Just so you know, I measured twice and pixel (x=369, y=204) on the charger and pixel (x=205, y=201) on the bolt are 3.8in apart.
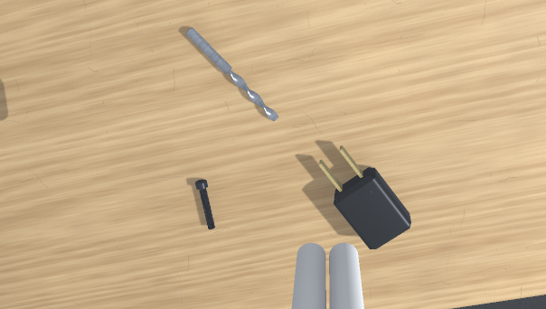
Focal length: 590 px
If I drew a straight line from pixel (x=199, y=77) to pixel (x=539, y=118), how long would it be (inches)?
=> I get 7.4in.
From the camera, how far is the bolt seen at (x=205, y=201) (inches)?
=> The camera is 13.9in from the bolt seen at (x=205, y=201).
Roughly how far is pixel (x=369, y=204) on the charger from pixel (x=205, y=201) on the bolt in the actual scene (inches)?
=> Straight line: 3.8in.
